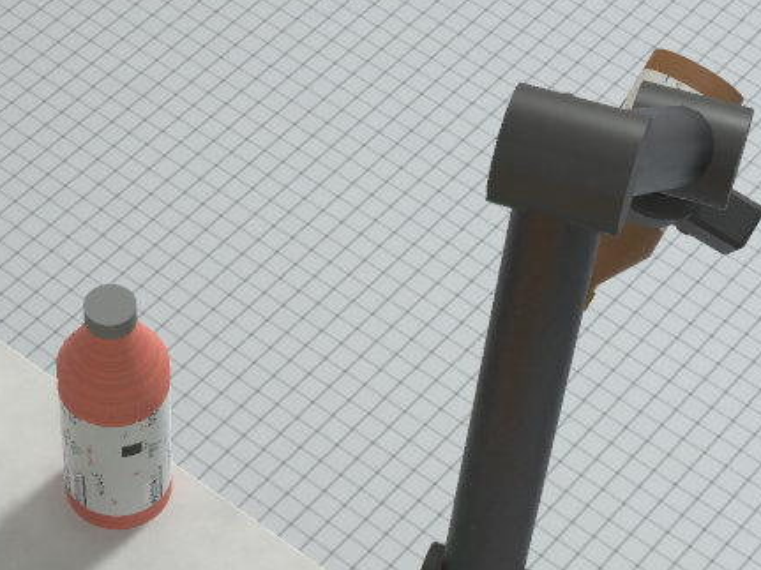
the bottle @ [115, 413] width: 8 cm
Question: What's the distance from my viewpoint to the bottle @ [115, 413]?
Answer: 172 cm.

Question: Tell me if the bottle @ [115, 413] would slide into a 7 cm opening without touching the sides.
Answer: No.

